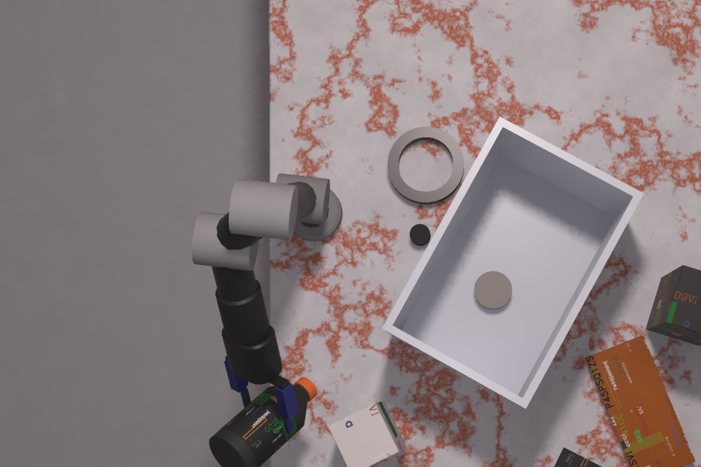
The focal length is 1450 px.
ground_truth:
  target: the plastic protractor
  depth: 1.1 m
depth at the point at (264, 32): 2.72 m.
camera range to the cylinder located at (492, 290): 1.97 m.
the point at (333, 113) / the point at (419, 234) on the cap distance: 0.21 m.
